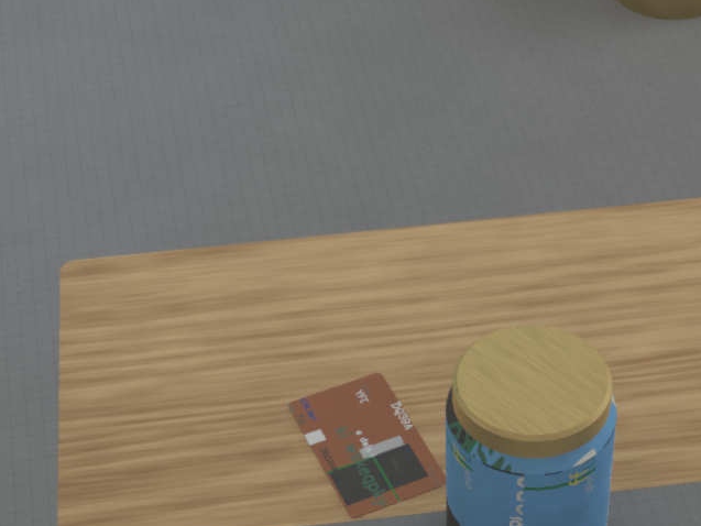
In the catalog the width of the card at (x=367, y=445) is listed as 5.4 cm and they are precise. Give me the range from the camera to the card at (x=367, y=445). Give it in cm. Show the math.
Real span ≈ 5.4 cm (from the question)
Opposite edges: (322, 469), (410, 420)
Span in pixels = √((410 − 322)² + (469 − 420)²) = 101 px
Focal length ≈ 1840 px
Depth = focal length × real span / span in pixels = 1840 × 5.4 / 101 = 98.4 cm
